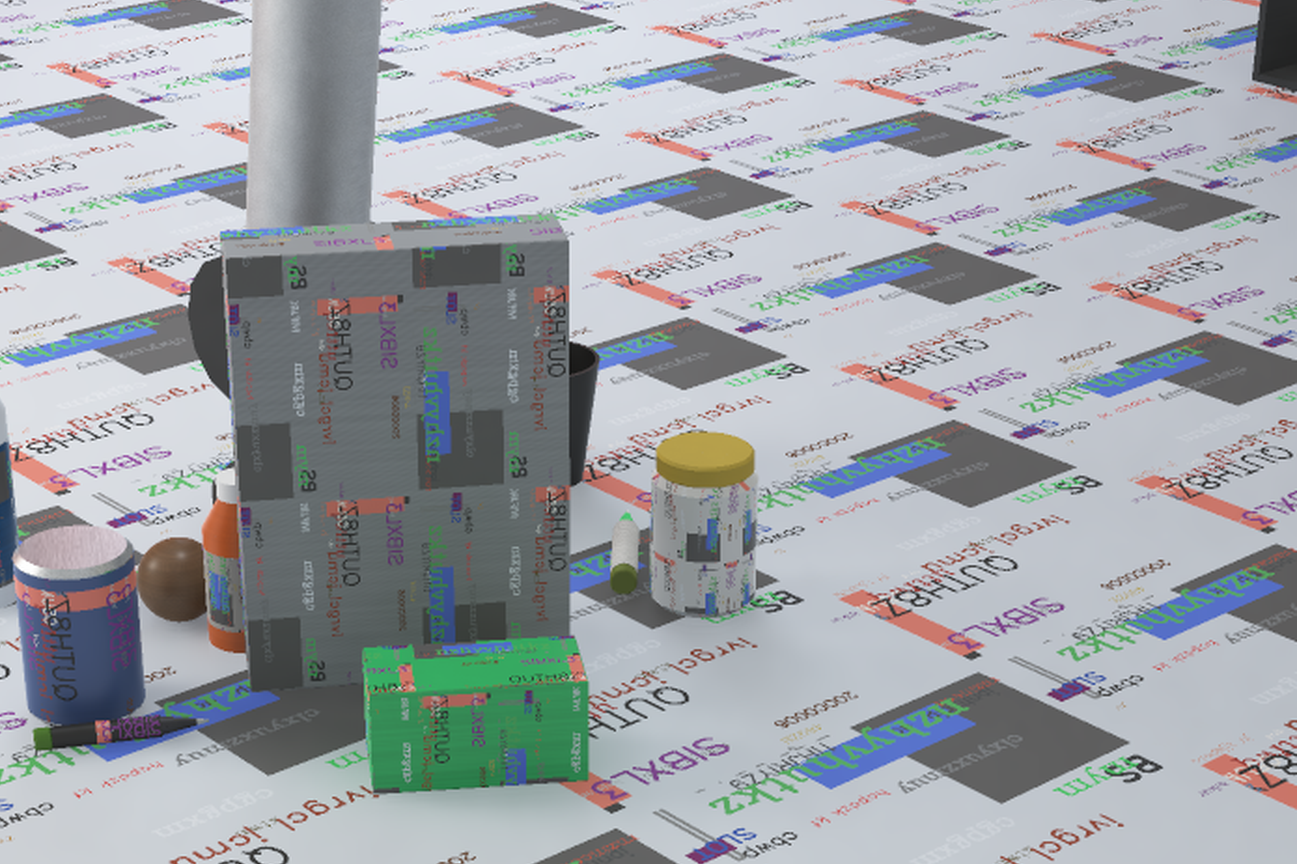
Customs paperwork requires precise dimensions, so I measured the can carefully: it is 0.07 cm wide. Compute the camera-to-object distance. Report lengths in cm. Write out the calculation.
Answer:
0.07 cm can't be right, so I'll go by the picture.
Physical span ~ 7.3 cm
Endpoints: (19, 630), (138, 618)
Span in pixels = sqrt((138 - 19)**2 + (630 - 618)**2) = 120 px
Focal length ~ 2850 px
Depth = focal length * physical span / span in pixels = 2850 * 7.3 / 120 = 173.4 cm
